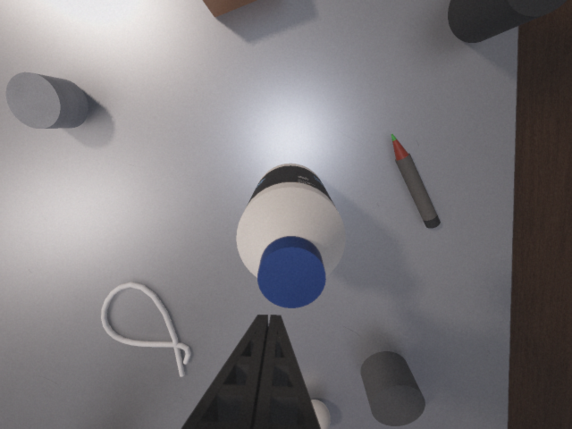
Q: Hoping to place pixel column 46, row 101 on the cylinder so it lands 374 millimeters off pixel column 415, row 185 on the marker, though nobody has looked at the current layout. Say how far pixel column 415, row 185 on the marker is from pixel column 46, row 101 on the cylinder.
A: about 288 millimeters
